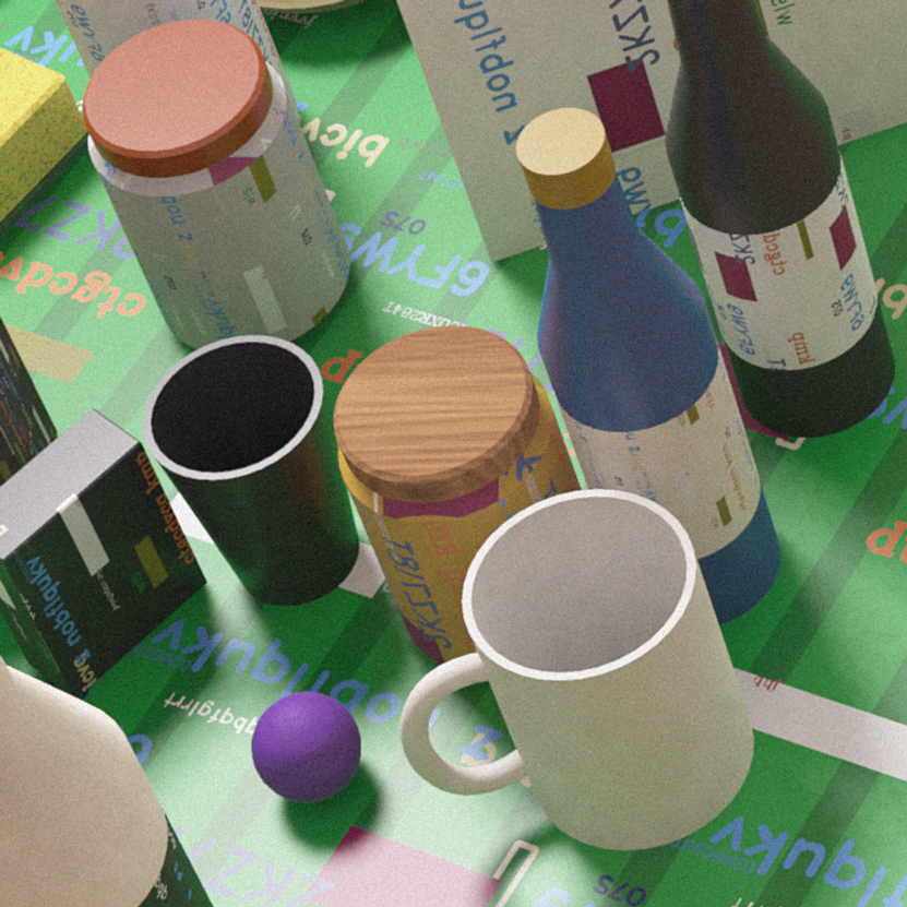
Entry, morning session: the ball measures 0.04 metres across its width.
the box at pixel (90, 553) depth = 1.67 metres.
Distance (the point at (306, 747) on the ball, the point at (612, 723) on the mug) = 0.14 metres.
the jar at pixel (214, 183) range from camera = 1.72 metres.
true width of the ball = 0.04 metres.
